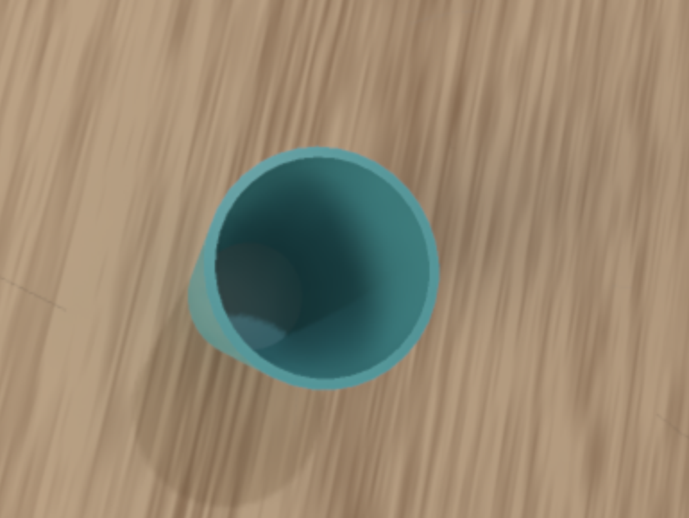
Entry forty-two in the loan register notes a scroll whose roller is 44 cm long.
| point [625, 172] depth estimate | 42.1 cm |
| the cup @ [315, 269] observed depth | 34.9 cm |
